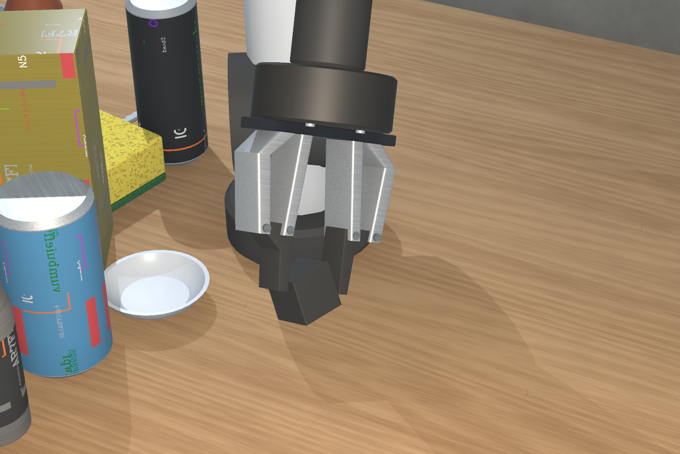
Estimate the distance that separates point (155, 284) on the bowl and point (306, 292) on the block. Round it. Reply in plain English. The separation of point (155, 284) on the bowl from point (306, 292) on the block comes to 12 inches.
Straight-line distance, point (155, 284) on the bowl to point (306, 292) on the block: 12 inches.
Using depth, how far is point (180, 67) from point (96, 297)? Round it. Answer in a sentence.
The vector from point (180, 67) to point (96, 297) has a length of 10 inches.
